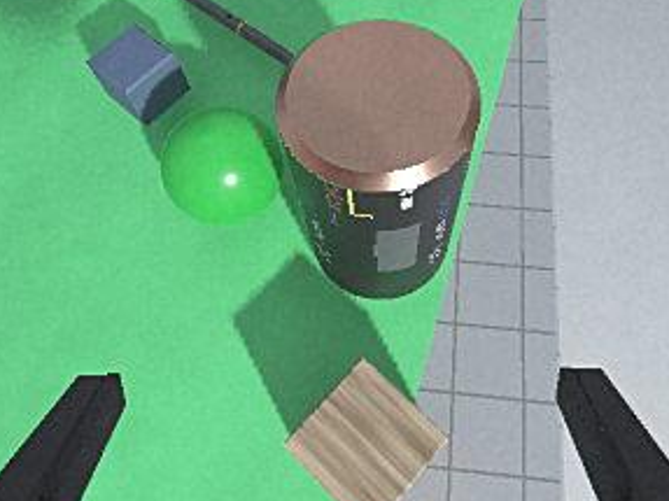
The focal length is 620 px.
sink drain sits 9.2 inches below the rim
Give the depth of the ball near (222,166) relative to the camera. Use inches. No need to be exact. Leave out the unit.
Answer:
10
